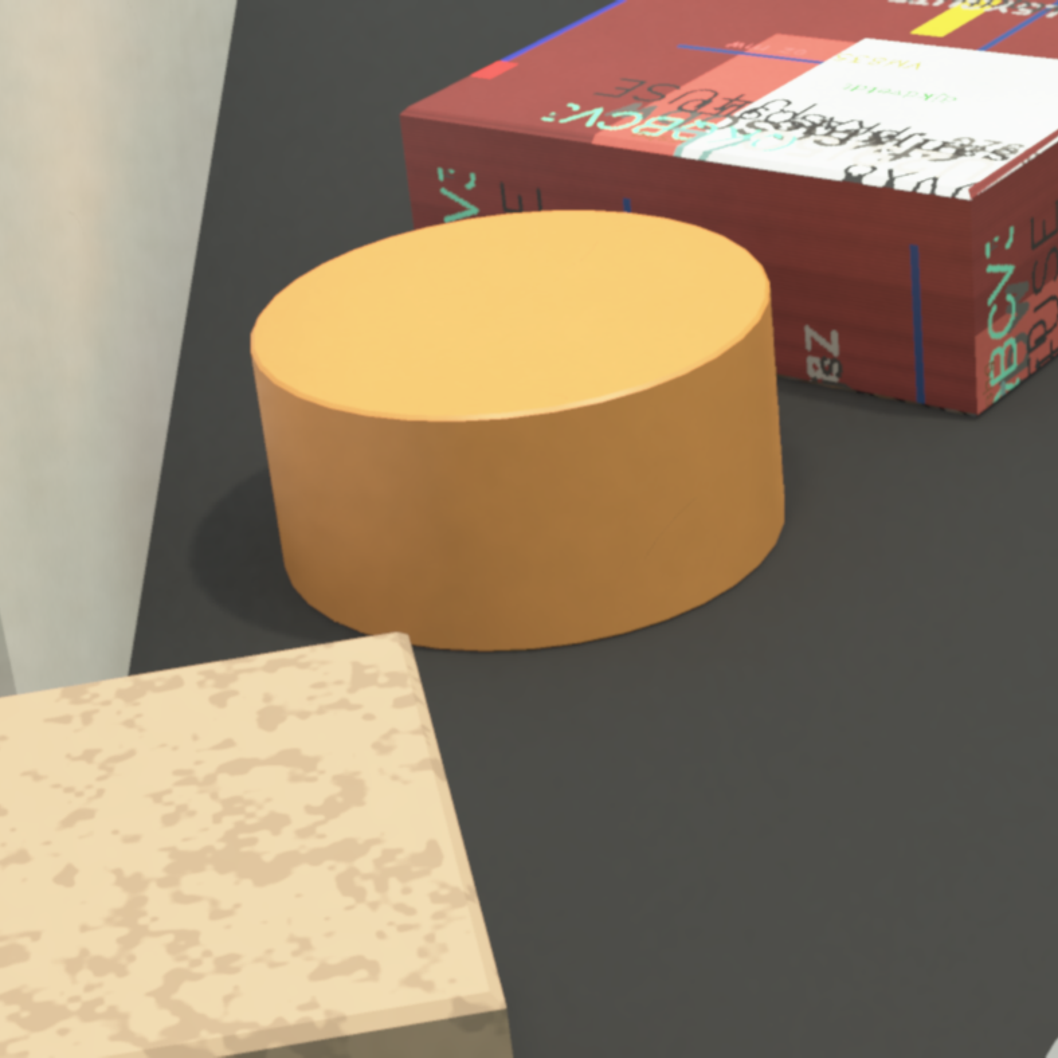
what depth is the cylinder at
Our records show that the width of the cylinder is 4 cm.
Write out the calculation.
Actual span = 4.0 cm, as given
Endpoints: (269, 463), (776, 399)
Span in pixels = √((776 - 269)² + (463 - 399)²) = 511 px
Focal length ≈ 2820 px
Depth = focal length · actual span / span in pixels = 2820 · 4.0 / 511 = 22.1 cm
